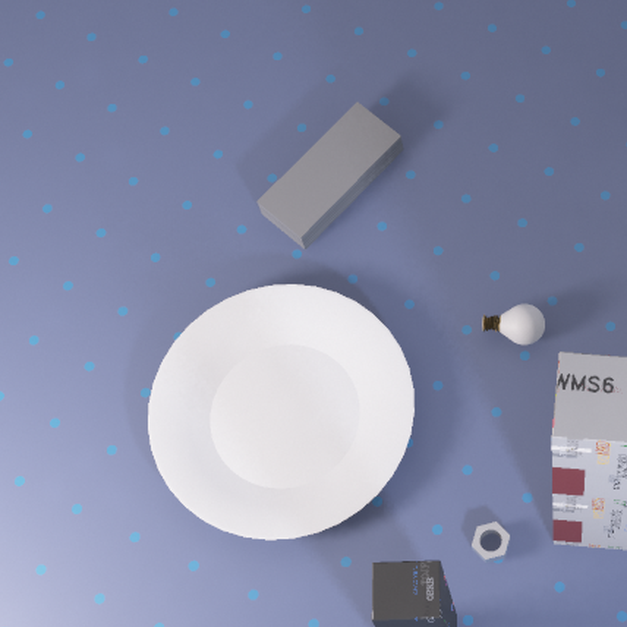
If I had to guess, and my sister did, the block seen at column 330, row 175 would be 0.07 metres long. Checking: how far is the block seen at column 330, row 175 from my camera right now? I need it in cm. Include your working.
Physical span ~ 12.2 cm
Opposite edges: (278, 228), (383, 123)
Span in pixels = sqrt((383 - 278)**2 + (228 - 123)**2) = 148 px
Focal length ~ 1680 px
Distance from the camera = focal length * physical span / span in pixels = 1680 * 12.2 / 148 = 138.5 cm
